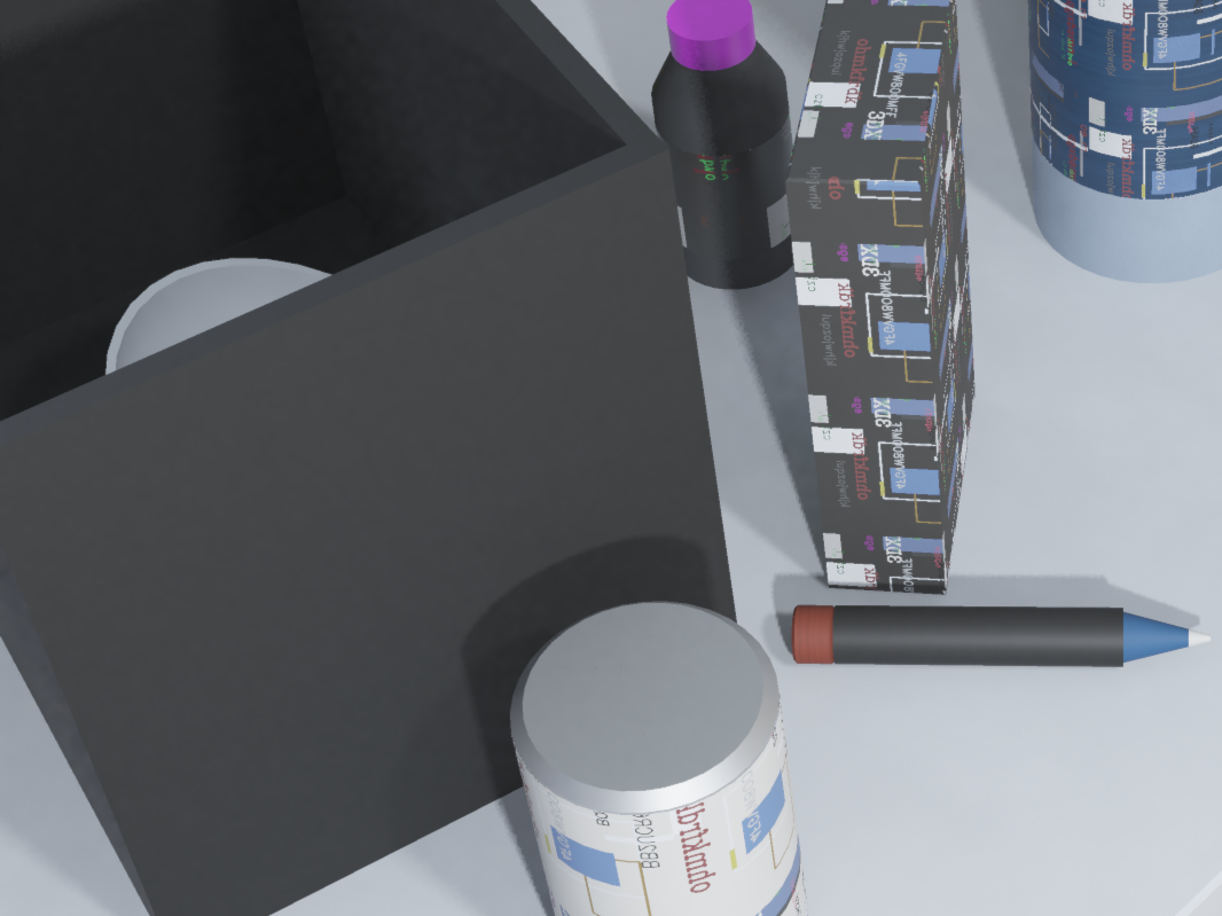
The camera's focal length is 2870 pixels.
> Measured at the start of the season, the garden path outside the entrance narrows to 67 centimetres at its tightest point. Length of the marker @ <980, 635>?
13.2 centimetres.
